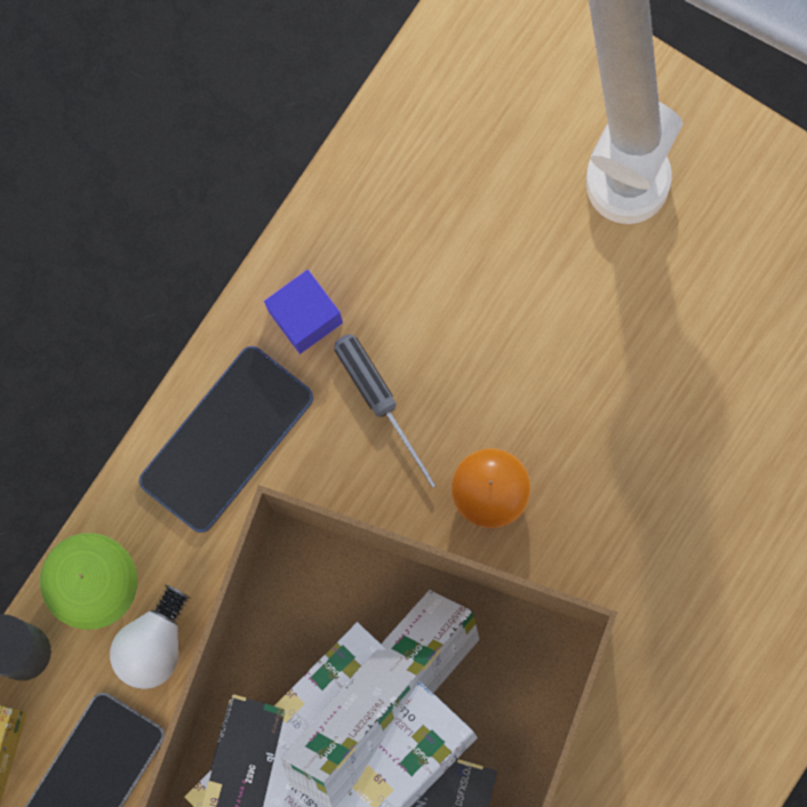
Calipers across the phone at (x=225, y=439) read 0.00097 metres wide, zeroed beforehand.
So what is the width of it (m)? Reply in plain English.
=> It looks closer to 0.07 metres, so I'd double-check that 0.00097 metres.
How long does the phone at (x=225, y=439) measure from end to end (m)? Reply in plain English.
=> My estimate is 0.15 metres.
